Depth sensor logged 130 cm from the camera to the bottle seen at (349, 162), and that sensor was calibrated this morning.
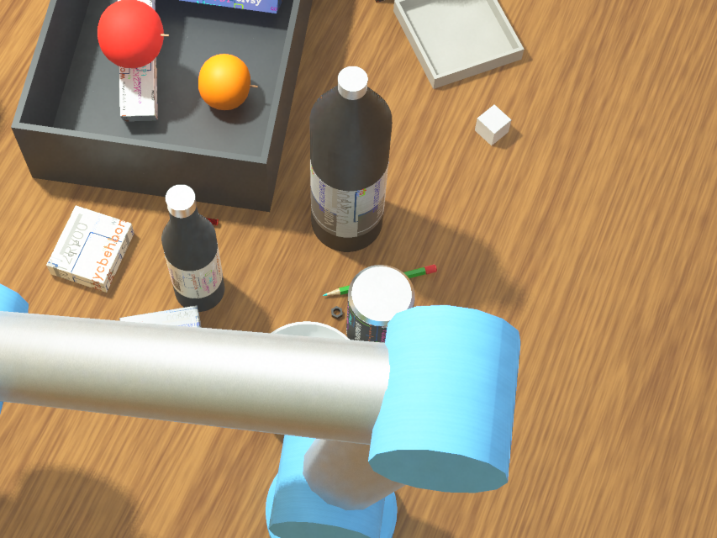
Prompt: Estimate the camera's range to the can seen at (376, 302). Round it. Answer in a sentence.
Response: The scene depth at the can seen at (376, 302) is 135 cm.

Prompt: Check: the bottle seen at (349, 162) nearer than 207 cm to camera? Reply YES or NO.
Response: YES

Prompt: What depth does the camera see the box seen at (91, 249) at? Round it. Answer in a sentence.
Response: Along the camera's viewing axis, the box seen at (91, 249) is 146 cm out.

